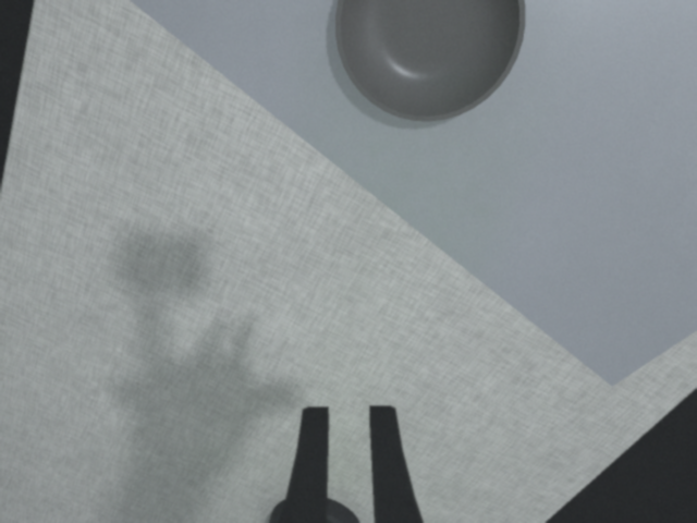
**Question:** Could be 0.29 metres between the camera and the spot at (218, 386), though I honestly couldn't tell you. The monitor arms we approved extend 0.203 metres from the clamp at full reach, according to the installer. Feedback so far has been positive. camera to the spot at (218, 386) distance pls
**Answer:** ~0.501 metres

